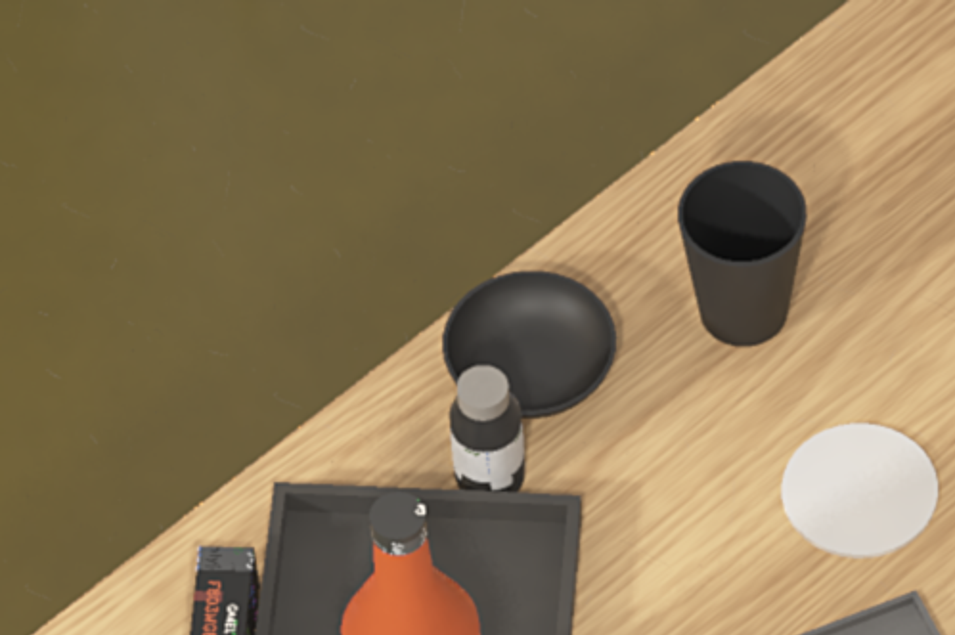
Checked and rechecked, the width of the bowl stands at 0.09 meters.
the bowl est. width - 0.09 meters
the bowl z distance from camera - 3.08 meters
